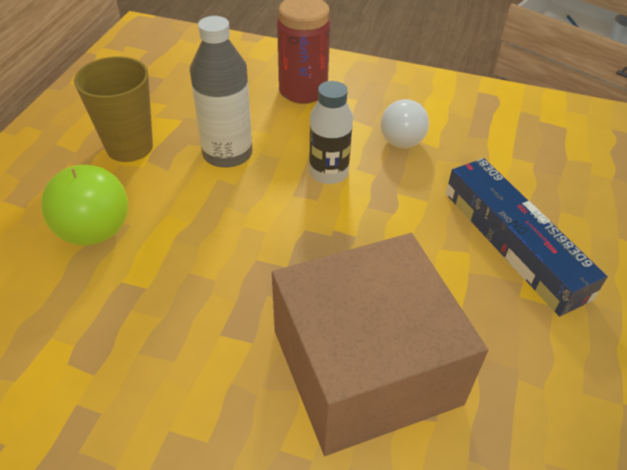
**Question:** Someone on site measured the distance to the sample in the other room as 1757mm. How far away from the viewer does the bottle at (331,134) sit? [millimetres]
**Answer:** Approx. 641mm

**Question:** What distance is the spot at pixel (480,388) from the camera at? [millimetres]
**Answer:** Approx. 525mm

